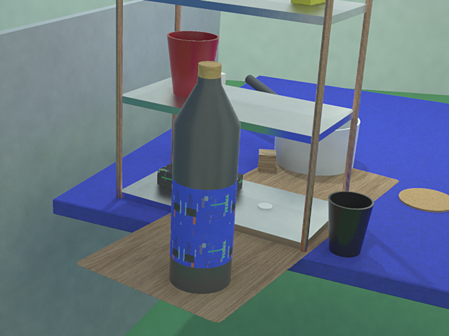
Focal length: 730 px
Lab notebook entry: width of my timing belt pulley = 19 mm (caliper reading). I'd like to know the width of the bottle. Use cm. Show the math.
Distance from the camera ≈ 95.8 cm
Opposite edges: (172, 176), (237, 178)
Size in the image = √((237 - 172)² + (178 - 176)²) = 65 px
Physical size = distance from the camera · size in the image / focal length = 95.8 · 65 / 730 = 8.5 cm
